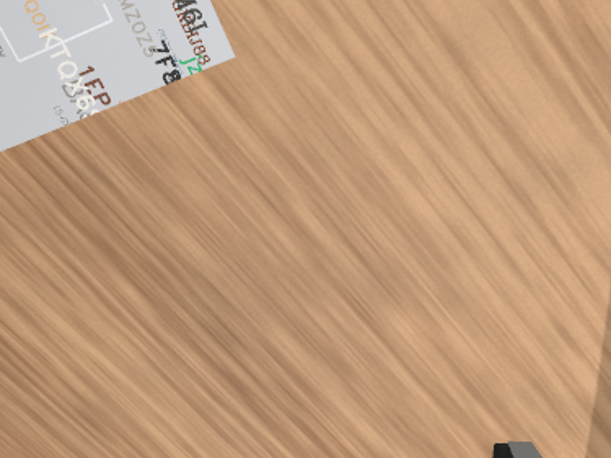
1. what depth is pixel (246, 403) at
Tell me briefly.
Maybe 22.6 cm.
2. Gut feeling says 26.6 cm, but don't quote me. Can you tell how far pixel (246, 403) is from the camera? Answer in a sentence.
Its depth is about 22.6 cm.
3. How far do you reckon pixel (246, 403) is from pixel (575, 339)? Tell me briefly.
Straight line: 10.2 cm.
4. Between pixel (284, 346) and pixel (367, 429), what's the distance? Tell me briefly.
Estimated: 4 cm.
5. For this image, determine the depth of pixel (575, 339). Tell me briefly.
Roughly 20.2 cm from the viewpoint.
